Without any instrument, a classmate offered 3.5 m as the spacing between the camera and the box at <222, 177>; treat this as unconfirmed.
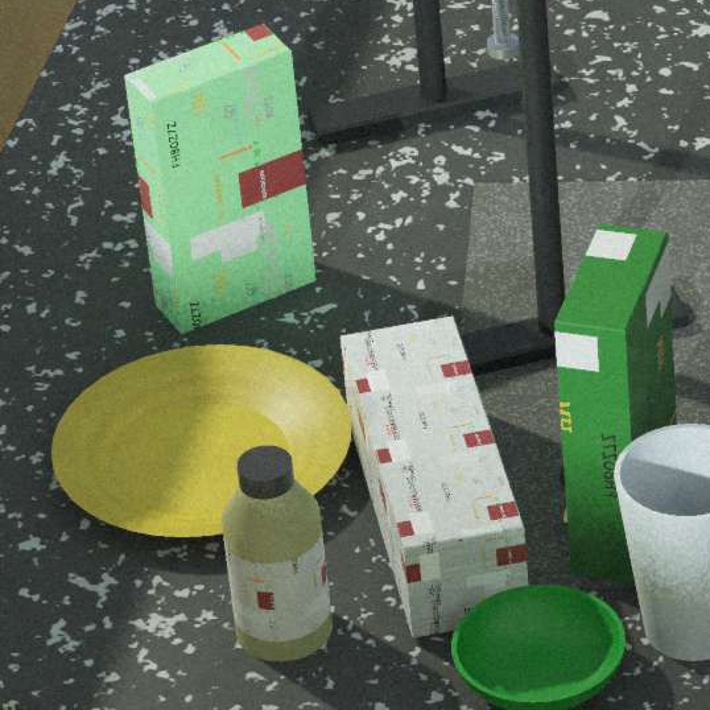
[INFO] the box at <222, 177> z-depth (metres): 2.6
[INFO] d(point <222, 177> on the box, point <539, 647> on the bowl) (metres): 0.4
